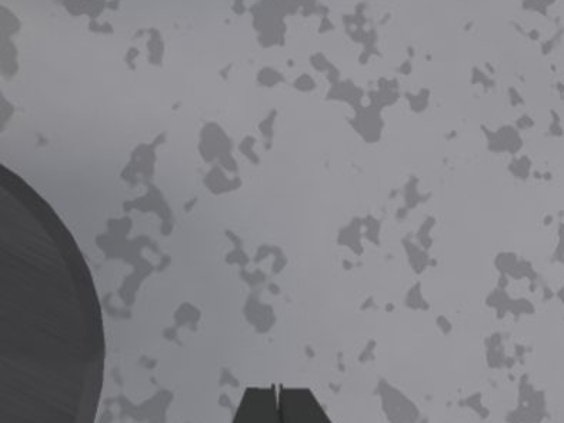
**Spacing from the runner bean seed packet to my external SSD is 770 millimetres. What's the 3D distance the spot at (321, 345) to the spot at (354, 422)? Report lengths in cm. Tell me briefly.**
~2.2 centimeters

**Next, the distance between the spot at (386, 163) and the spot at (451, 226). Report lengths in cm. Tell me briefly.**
My estimate is 2.6 centimeters.

